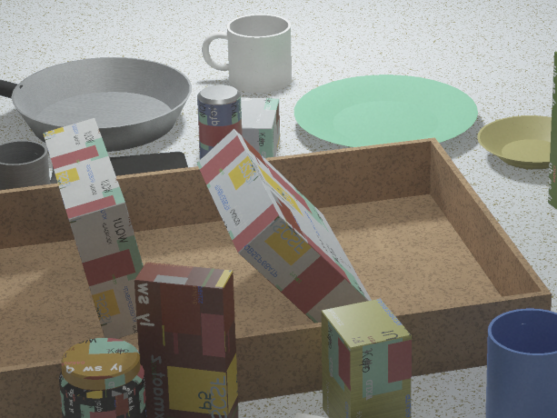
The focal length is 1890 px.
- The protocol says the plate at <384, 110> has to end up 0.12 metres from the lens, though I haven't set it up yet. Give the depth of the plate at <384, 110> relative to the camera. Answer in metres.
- 2.55 metres
